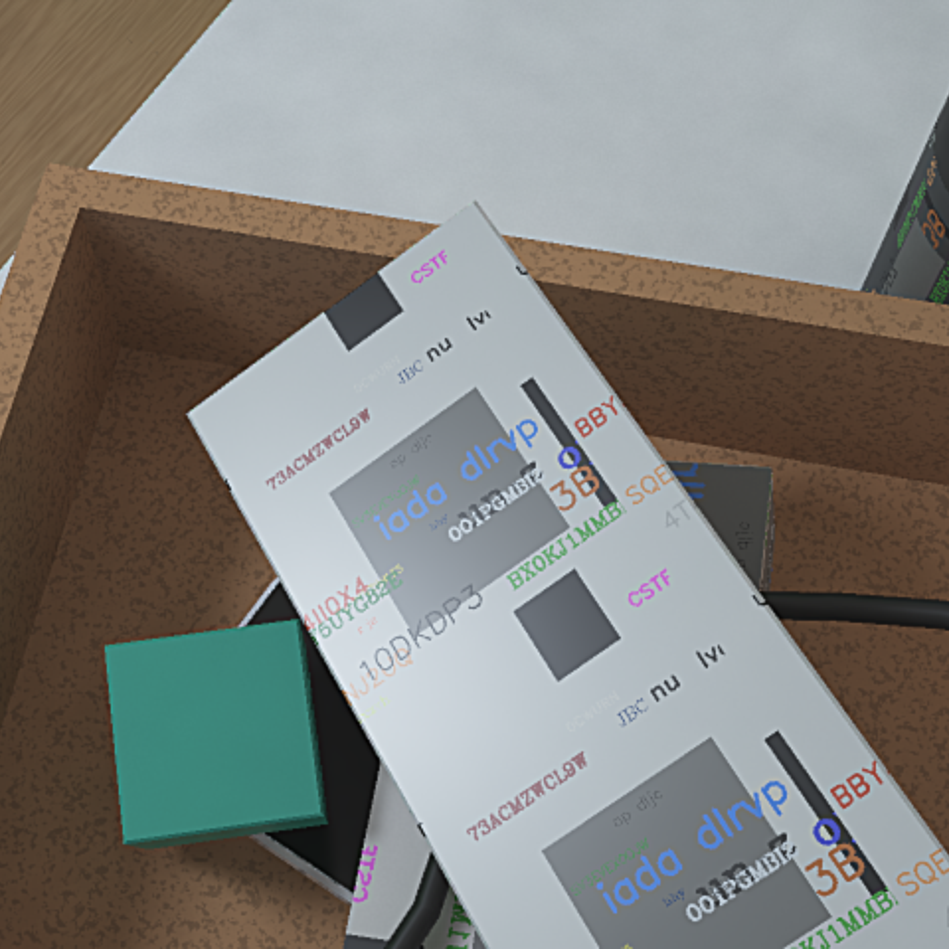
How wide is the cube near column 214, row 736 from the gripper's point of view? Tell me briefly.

4.7 cm or so.

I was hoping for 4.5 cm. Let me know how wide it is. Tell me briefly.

4.7 cm or so.

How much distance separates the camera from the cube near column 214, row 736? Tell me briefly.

38.8 cm or so.

